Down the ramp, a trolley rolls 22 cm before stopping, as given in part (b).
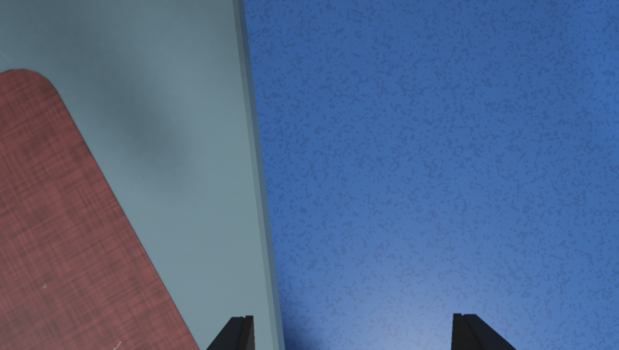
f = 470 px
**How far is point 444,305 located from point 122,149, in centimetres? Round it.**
Straight line: 84 cm.

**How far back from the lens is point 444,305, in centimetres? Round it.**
Its depth is about 91 cm.

